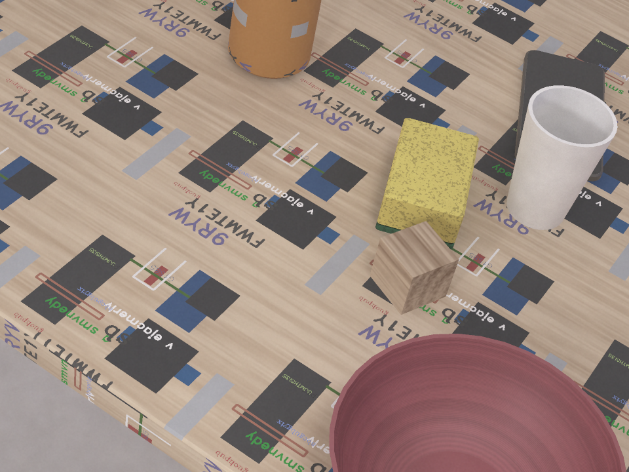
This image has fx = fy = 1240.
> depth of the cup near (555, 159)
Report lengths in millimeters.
919 millimetres
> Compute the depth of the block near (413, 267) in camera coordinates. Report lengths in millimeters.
877 millimetres
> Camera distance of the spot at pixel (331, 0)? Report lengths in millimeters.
1149 millimetres
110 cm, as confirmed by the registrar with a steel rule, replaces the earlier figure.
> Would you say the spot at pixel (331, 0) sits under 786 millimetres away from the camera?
No
